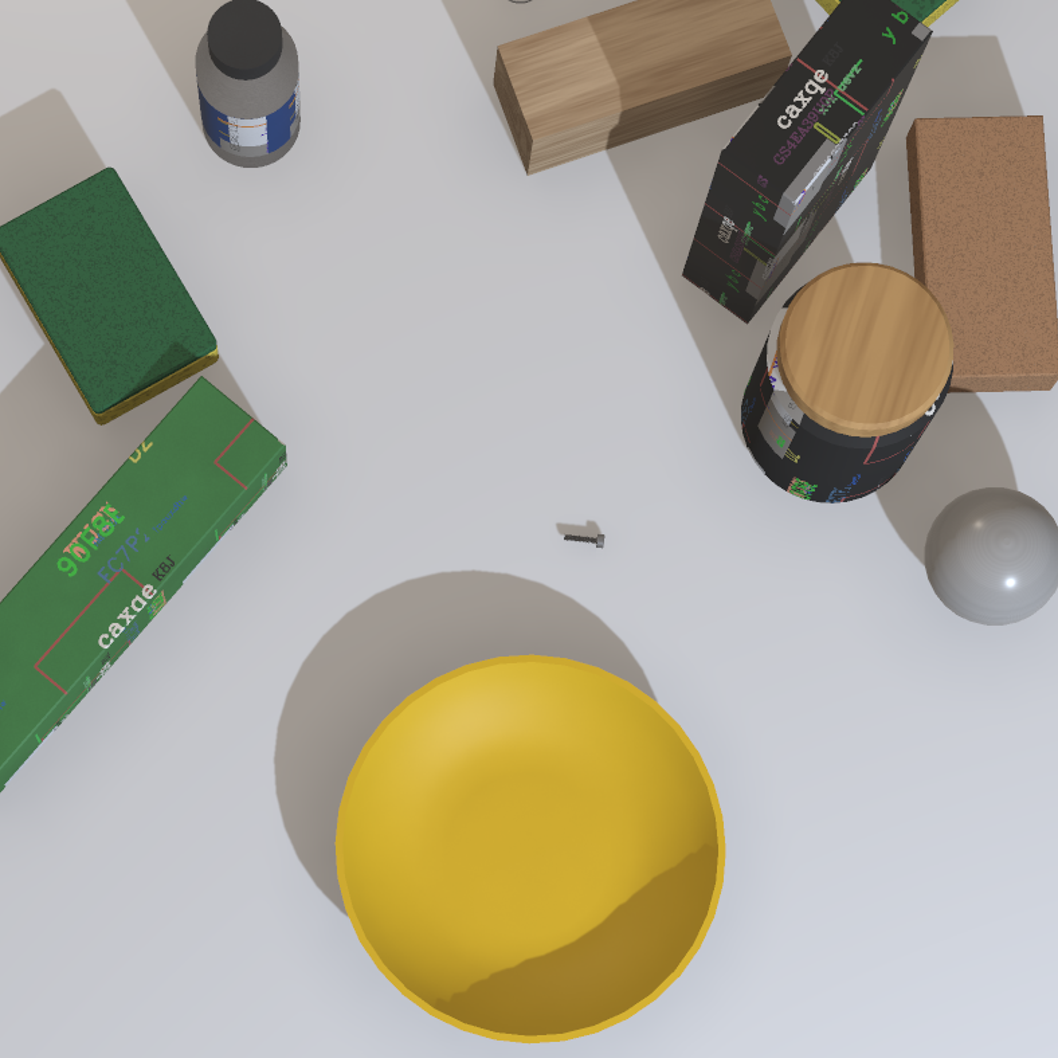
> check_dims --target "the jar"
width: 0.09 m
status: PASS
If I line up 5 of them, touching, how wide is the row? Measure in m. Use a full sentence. That would be 0.45 m.
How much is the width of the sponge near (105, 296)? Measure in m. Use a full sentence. Width-wise, the sponge near (105, 296) comes in at 0.08 m.
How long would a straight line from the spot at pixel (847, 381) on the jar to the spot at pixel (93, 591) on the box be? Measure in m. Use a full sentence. The distance from the spot at pixel (847, 381) on the jar to the spot at pixel (93, 591) on the box is 0.39 m.
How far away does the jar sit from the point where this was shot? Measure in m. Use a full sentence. The range from the camera to the jar is 1.72 m.
